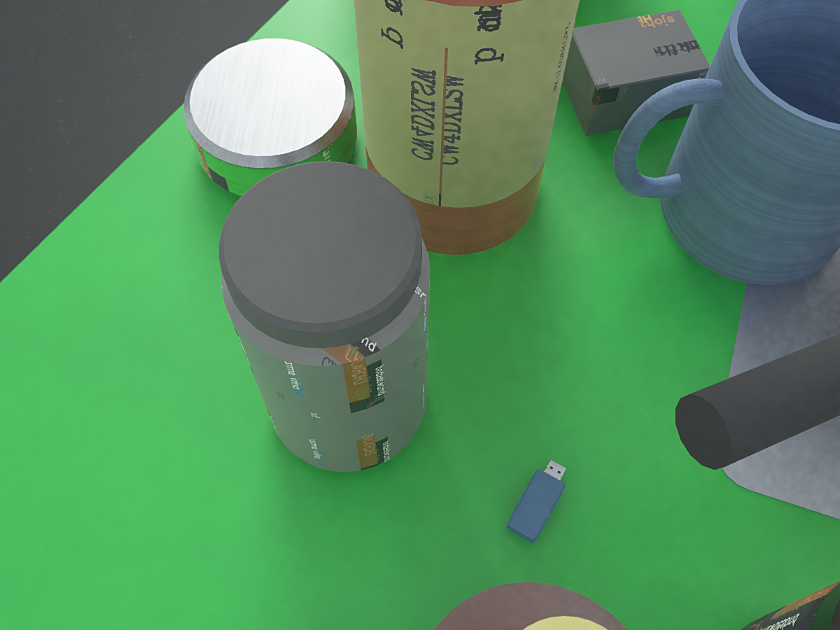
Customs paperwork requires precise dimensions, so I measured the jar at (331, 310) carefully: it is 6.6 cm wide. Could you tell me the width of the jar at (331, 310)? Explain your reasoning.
True size = 6.6 cm (your figure)
Answer: 6.6 cm
